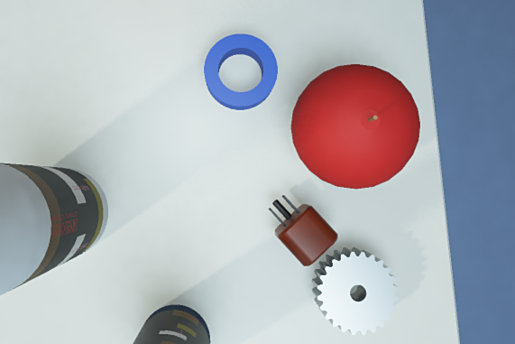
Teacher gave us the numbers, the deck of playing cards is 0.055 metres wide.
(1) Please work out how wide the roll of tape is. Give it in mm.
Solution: 52
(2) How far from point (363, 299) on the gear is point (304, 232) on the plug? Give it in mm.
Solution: 63
